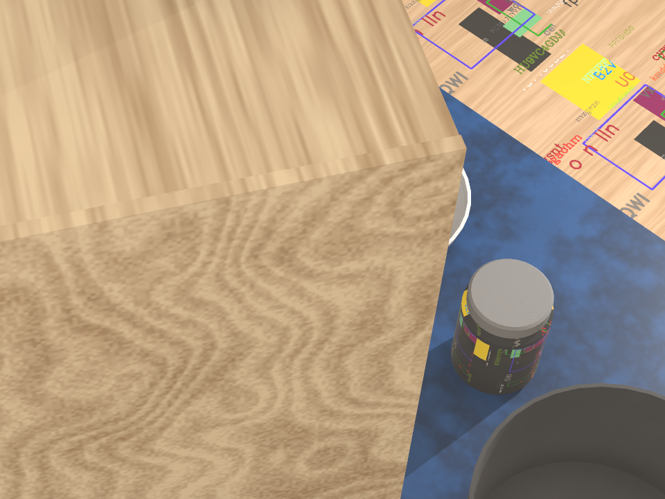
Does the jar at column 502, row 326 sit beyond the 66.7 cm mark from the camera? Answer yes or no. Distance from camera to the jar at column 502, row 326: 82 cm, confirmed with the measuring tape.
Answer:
Yes.
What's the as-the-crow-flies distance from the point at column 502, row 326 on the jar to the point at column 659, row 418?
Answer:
10.2 cm.
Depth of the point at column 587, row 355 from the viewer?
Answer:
90.3 cm.
